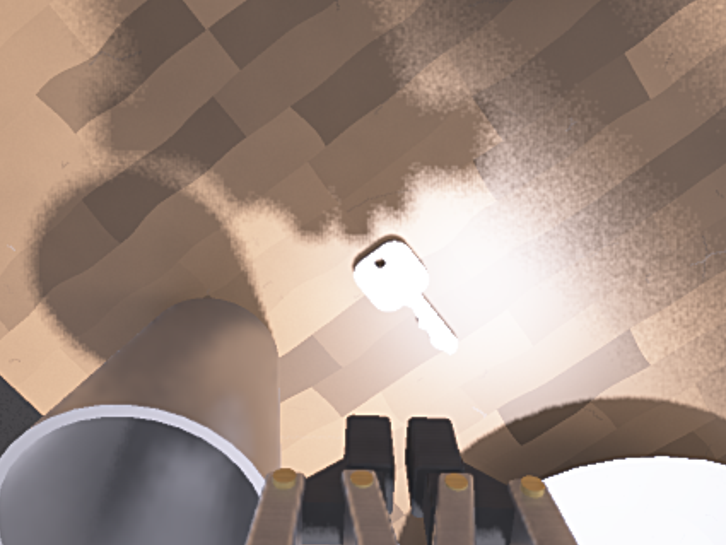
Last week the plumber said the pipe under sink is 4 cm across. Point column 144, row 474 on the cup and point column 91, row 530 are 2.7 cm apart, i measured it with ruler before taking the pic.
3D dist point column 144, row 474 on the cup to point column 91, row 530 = 2.7 cm
